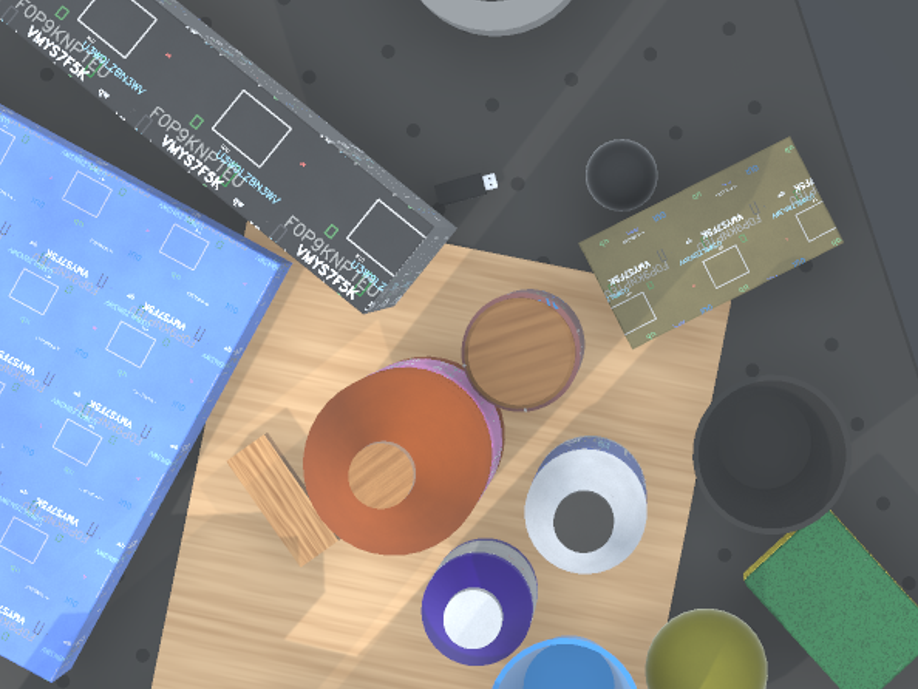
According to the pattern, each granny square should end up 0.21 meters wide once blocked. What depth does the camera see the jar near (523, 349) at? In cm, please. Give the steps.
Actual size ≈ 6.1 cm
Edge pixels: (462, 350), (583, 350)
Apparent size = 583 - 462 = 121 px
Focal length ≈ 3250 px
Depth = focal length × actual size / apparent size = 3250 × 6.1 / 121 = 163.8 cm
